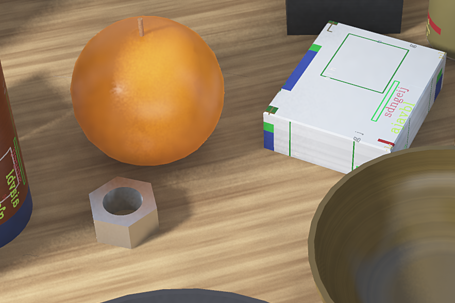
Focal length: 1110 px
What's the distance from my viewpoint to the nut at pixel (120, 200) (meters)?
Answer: roughly 0.577 m
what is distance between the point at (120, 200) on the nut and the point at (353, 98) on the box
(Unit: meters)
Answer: roughly 0.138 m
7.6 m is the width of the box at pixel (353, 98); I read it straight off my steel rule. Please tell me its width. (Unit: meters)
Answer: About 0.08 m, going by the photo. Is 7.6 m a typo?
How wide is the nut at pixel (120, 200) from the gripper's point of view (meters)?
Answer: roughly 0.032 m
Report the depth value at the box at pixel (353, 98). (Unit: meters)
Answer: roughly 0.607 m
